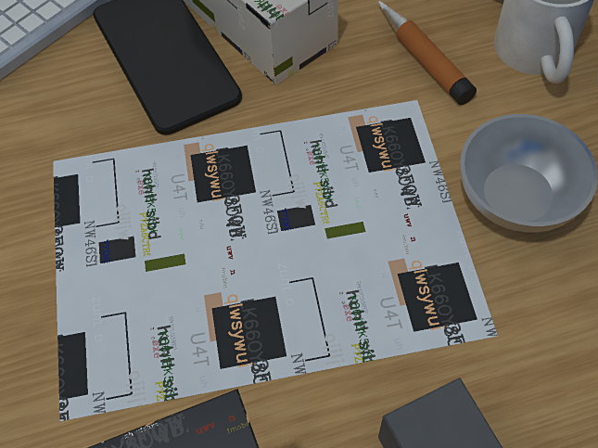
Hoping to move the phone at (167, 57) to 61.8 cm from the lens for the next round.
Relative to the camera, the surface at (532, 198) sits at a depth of 55.8 cm.
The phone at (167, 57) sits 63.4 cm from the camera.
